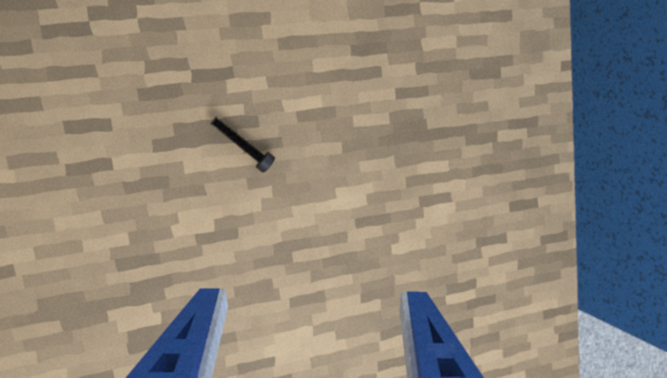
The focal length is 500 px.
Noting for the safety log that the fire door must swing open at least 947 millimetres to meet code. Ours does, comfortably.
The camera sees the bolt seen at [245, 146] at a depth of 362 millimetres.
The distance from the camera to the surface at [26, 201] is 337 millimetres.
